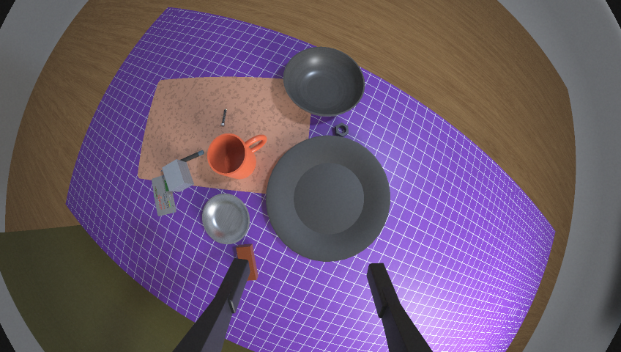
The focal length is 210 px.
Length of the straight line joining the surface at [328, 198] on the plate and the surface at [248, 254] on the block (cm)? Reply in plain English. That's roughly 19.1 centimetres.
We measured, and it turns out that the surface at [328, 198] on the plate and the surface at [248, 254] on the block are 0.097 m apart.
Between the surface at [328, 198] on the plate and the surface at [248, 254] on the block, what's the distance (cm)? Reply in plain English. It's 9.7 centimetres, as stated.
